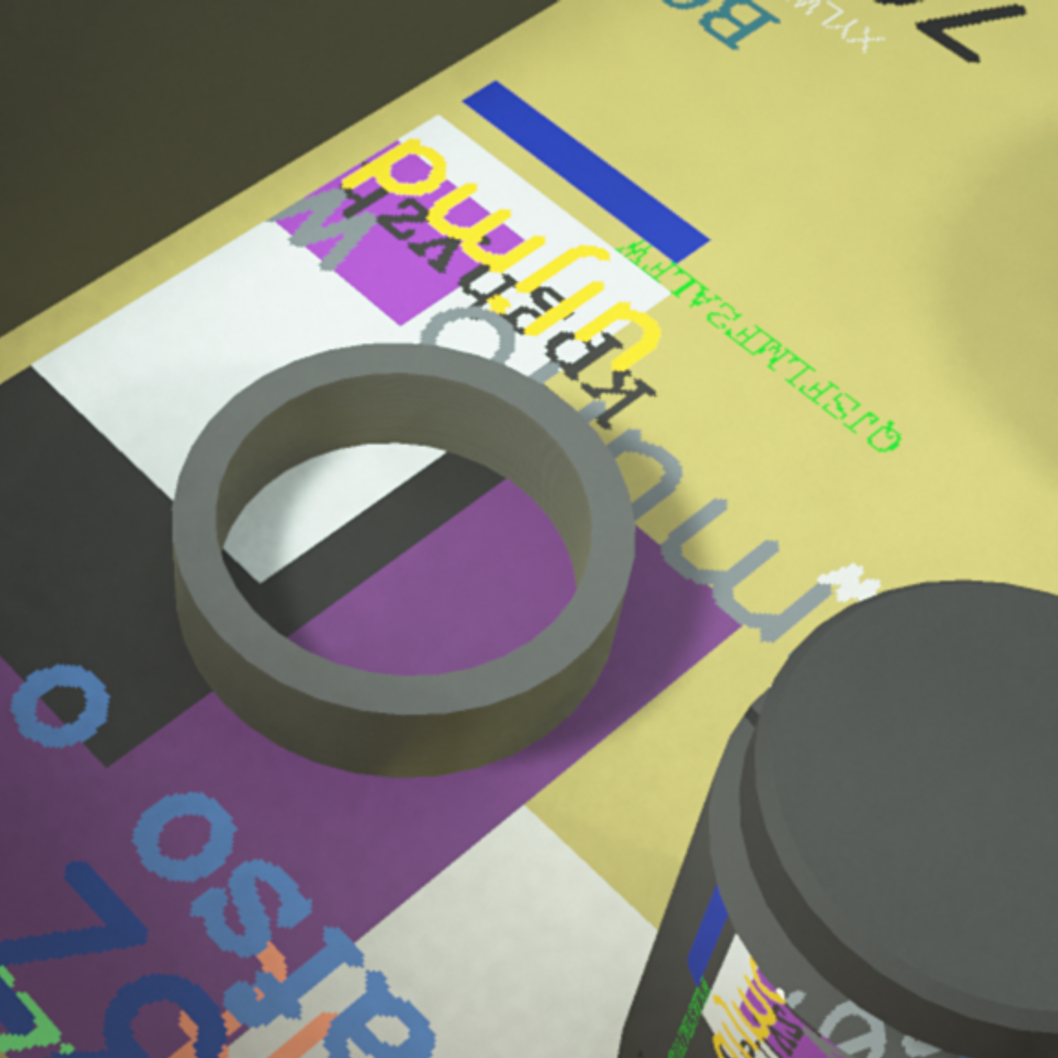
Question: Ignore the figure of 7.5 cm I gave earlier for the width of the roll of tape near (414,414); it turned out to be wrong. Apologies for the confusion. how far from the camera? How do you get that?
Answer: Physical size ≈ 9.1 cm
Endpoints: (175, 560), (632, 560)
Size in the image = 632 - 175 = 457 px
Focal length ≈ 2090 px
Distance = focal length × physical size / size in the image = 2090 × 9.1 / 457 = 41.6 cm
